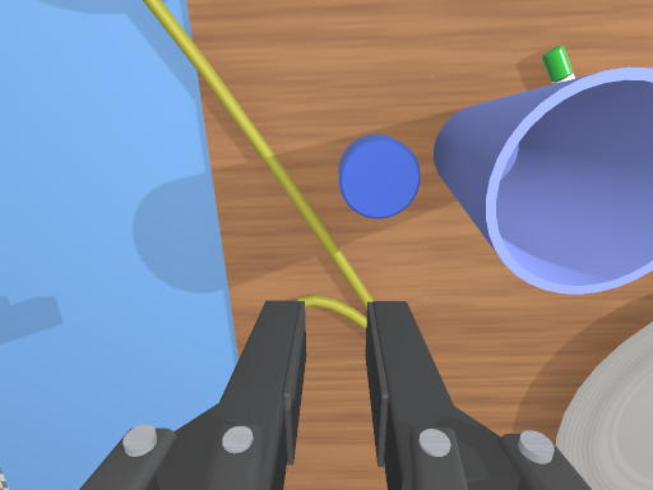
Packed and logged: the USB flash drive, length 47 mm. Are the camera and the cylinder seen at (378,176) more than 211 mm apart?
nope
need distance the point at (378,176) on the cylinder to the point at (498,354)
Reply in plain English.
It comes to 151 mm.
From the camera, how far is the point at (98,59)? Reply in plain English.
Somewhere near 189 mm.
